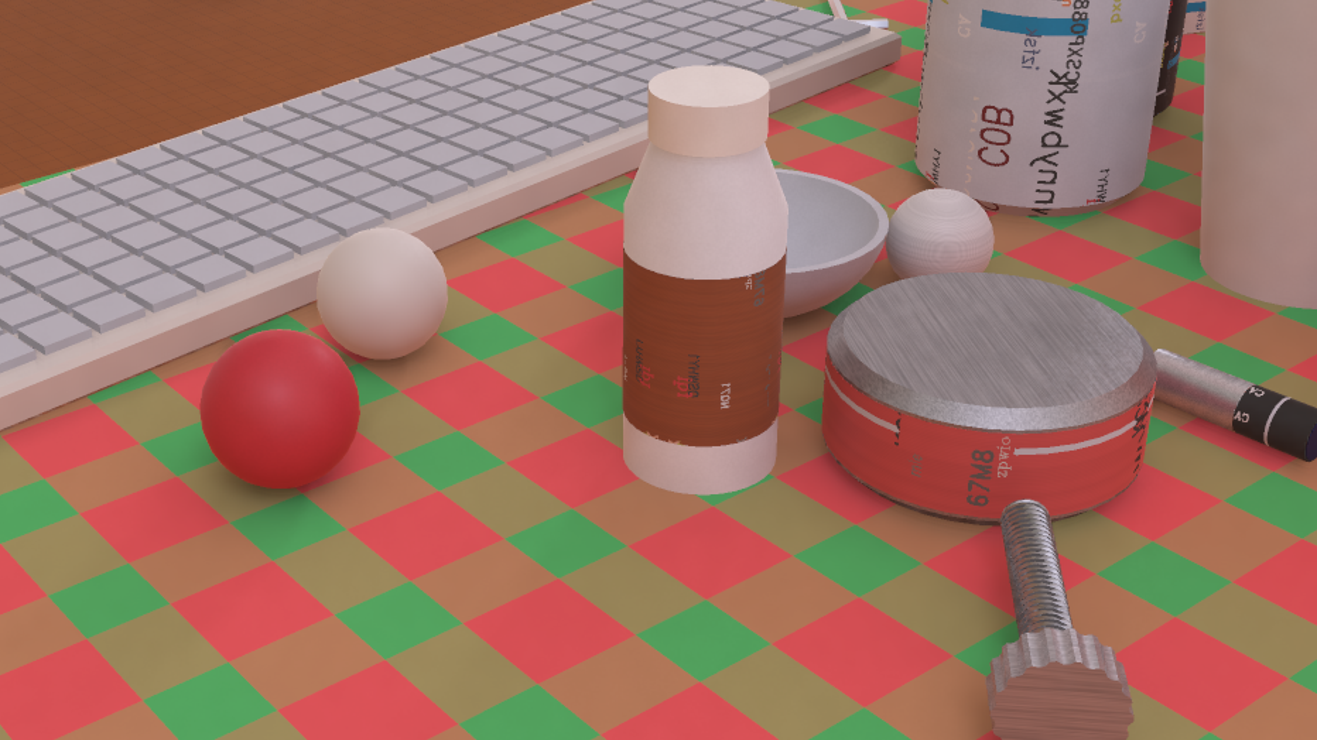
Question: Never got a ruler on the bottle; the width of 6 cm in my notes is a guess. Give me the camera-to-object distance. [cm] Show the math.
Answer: True size ≈ 4.1 cm
Edge pixels: (623, 279), (784, 279)
Size in the image = 784 - 623 = 161 px
Focal length ≈ 1830 px
Depth = focal length * true size / size in the image = 1830 * 4.1 / 161 = 46.6 cm
